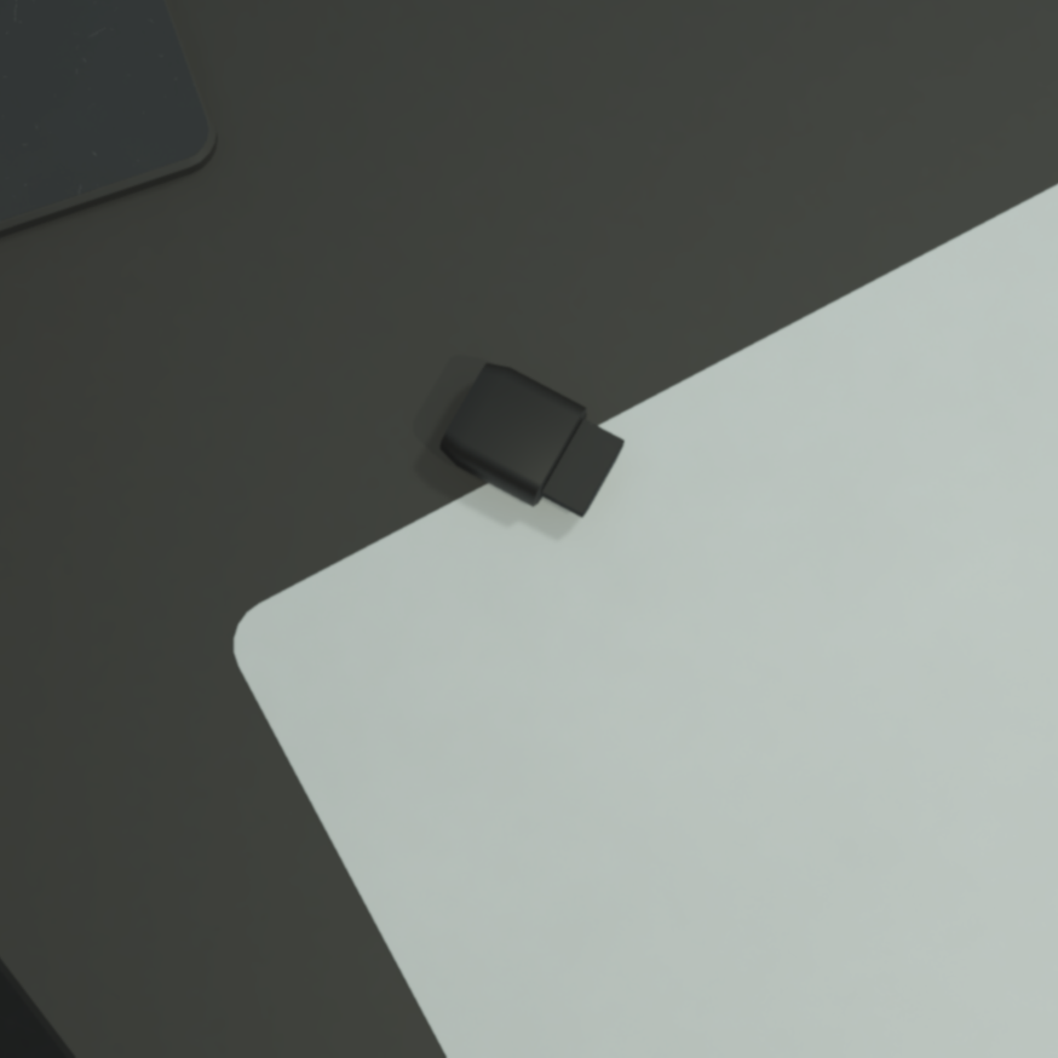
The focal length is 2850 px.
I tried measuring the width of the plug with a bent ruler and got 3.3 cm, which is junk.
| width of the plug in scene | 3 cm. |
